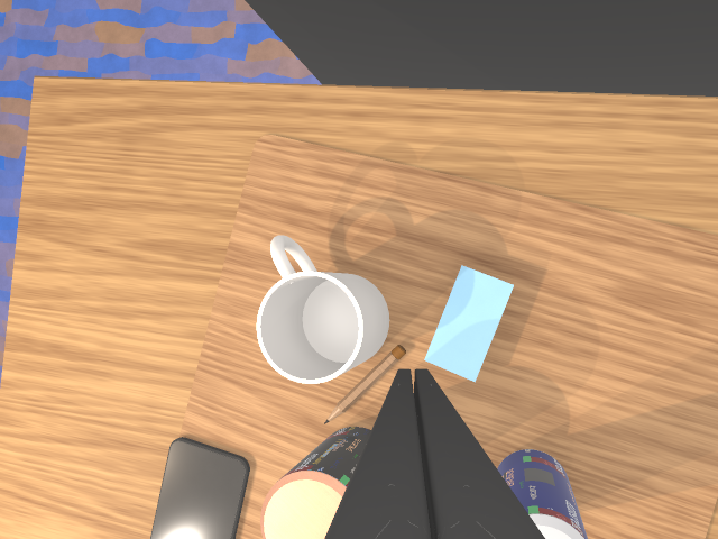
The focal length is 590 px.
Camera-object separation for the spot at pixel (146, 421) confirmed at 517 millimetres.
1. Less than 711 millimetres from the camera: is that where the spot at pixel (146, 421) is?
Yes.
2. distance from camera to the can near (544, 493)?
342 millimetres.
